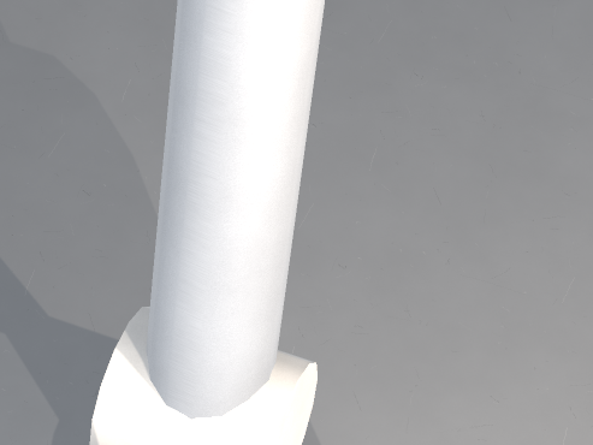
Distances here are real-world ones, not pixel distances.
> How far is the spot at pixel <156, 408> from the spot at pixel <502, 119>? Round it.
That's roughly 0.41m.
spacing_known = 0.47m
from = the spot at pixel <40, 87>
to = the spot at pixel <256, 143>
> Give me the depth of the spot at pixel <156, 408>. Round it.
The depth is 1.28m.
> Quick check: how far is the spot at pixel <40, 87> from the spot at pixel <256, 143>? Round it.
Straight line: 0.47m.
